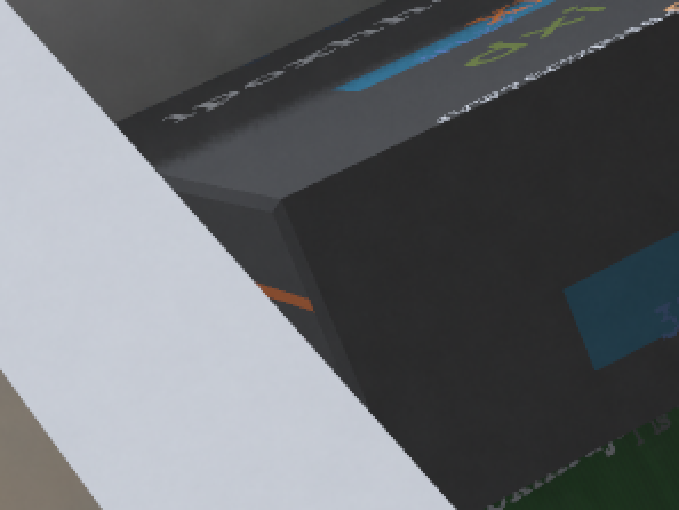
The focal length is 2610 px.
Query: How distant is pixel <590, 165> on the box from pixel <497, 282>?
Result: About 12 millimeters.
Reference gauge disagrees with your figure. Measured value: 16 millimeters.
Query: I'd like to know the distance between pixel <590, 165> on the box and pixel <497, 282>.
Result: 16 millimeters.
